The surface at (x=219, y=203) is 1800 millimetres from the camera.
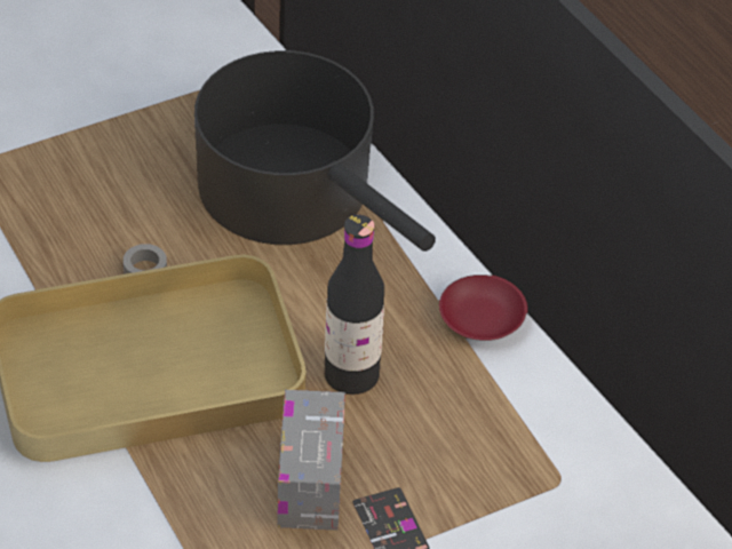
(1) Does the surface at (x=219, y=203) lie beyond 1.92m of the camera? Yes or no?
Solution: no
